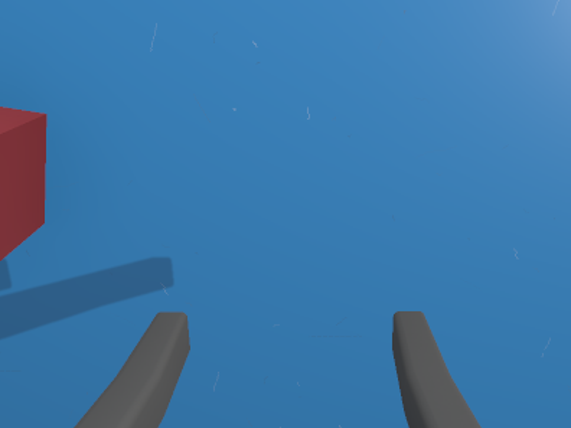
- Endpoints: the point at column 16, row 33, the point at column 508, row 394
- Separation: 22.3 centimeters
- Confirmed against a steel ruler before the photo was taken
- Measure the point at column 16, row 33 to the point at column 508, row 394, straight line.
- 22.3 centimeters
